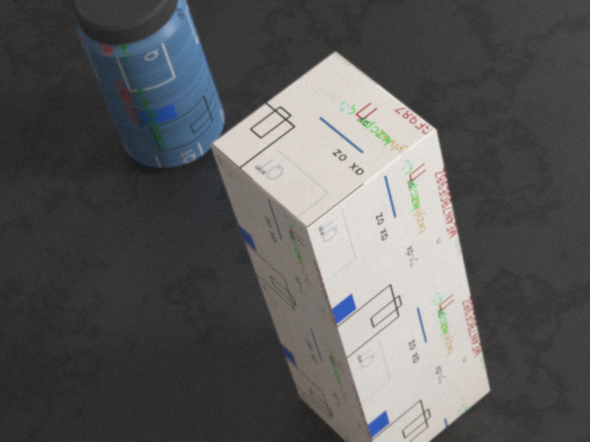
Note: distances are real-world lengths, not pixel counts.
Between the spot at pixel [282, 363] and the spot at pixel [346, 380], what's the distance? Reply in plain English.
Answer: It's about 4.6 in.
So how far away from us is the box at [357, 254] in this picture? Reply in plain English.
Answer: About 31.7 in from the camera.
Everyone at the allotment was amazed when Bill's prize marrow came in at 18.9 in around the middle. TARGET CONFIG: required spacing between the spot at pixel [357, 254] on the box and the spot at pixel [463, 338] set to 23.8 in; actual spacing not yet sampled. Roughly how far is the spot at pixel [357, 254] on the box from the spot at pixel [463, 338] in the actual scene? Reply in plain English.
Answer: They're about 4.7 in apart.
